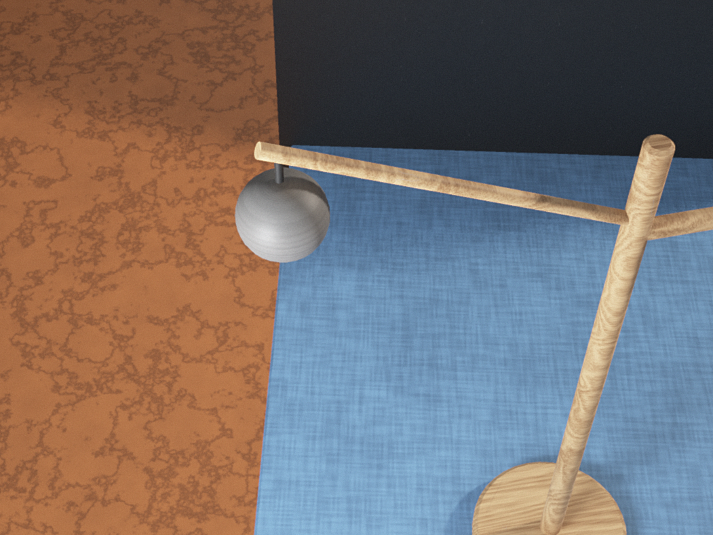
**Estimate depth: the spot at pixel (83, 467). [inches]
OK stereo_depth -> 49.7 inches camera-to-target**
49.7 inches

